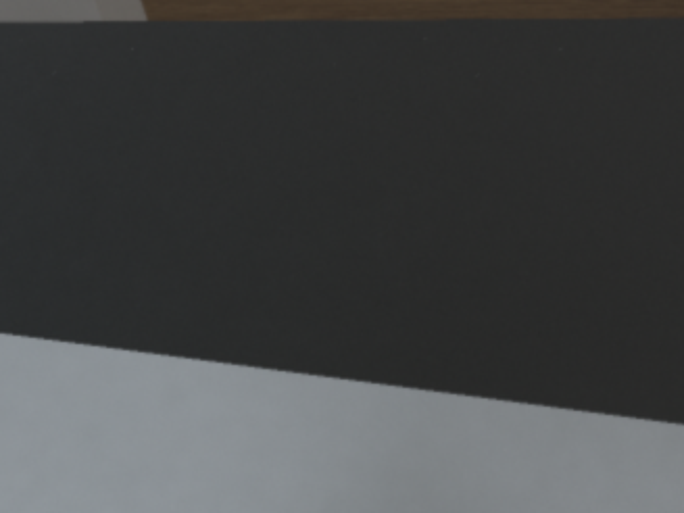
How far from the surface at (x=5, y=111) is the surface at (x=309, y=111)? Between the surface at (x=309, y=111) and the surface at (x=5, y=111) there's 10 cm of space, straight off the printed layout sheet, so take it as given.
The stated value is 10 cm.
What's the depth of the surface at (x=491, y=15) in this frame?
It's 172.1 cm away.
